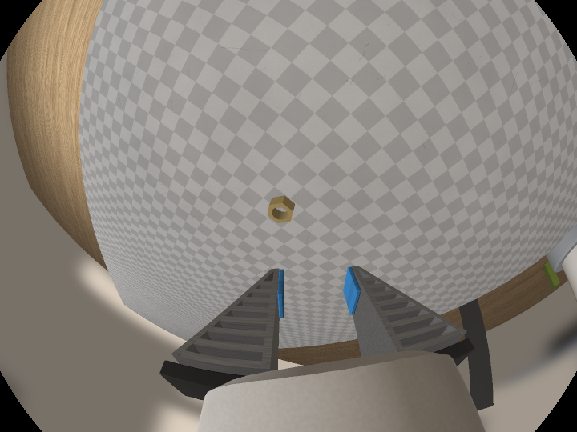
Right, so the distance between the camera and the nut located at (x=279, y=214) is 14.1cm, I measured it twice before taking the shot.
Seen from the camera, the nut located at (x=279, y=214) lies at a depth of 14.1cm.
